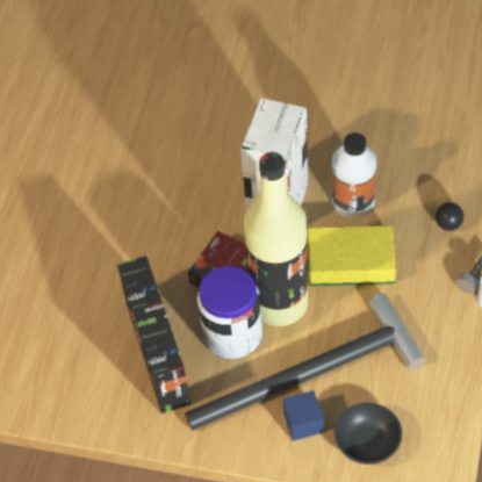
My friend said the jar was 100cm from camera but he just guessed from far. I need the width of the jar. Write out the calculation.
Depth ≈ 172.8 cm
Endpoints: (199, 316), (259, 307)
Span in pixels = √((259 − 199)² + (316 − 307)²) = 61 px
Focal length ≈ 1380 px
Real span = depth × span in pixels / focal length = 172.8 × 61 / 1380 = 7.6 cm
